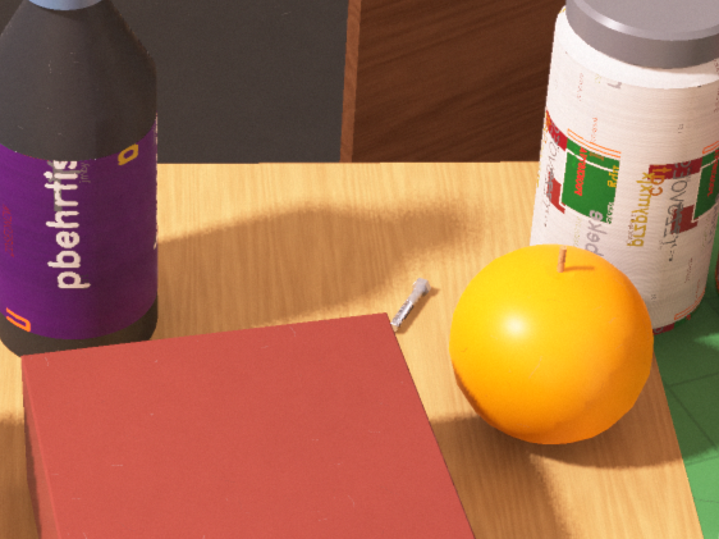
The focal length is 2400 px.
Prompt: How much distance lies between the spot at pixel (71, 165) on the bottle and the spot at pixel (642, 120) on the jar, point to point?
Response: Approximately 20 cm.

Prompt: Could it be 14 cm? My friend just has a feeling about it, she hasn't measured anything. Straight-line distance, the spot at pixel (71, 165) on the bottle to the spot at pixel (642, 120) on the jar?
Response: Estimated: 20 cm.

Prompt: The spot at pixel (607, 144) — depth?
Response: Somewhere near 85.1 cm.

